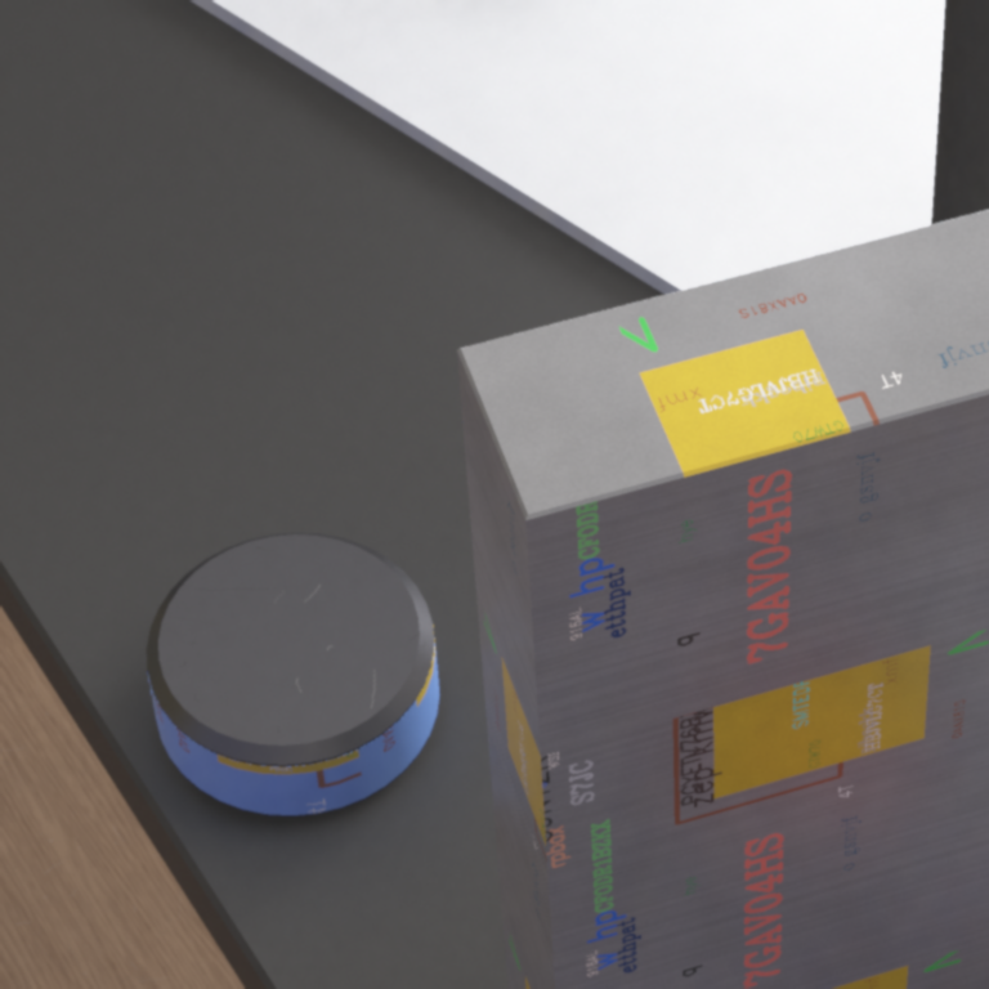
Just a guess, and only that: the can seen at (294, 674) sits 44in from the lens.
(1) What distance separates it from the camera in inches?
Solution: 45.6
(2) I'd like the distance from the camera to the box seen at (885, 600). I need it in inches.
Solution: 36.7
